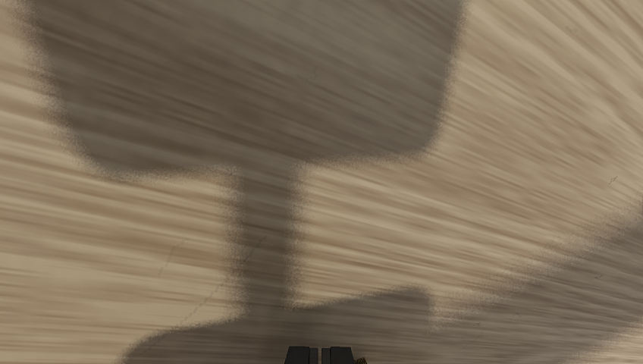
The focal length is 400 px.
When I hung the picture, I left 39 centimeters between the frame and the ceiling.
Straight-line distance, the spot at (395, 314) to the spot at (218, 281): 6 centimeters.
